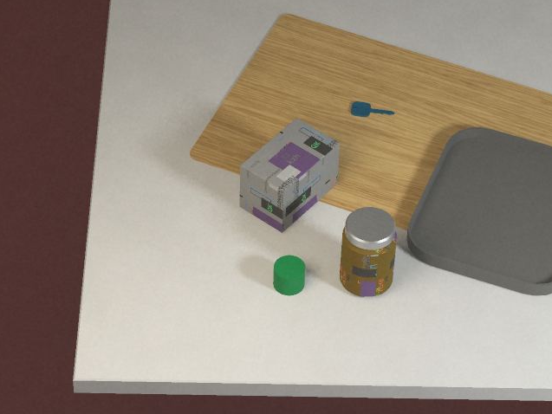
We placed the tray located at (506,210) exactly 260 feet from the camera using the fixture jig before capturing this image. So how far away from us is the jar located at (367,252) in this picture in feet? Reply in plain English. Roughly 7.9 feet from the viewpoint.
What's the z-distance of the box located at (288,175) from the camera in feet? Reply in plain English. Somewhere near 8.3 feet.
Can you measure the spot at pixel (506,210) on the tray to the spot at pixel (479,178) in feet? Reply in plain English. Looks like 0.2 feet.
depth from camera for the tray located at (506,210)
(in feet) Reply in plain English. That 260 feet doesn't fit this picture. I'd estimate 8.5 feet.
